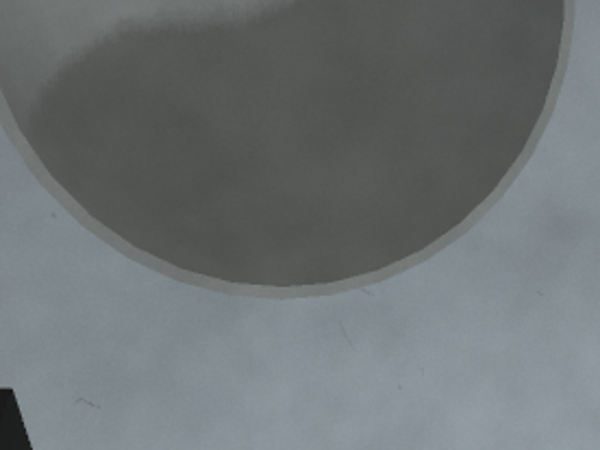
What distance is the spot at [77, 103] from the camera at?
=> 20.5 centimeters
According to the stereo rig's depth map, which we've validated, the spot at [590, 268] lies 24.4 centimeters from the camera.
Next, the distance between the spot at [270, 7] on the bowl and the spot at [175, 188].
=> 5.4 centimeters
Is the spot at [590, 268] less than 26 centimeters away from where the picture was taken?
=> yes
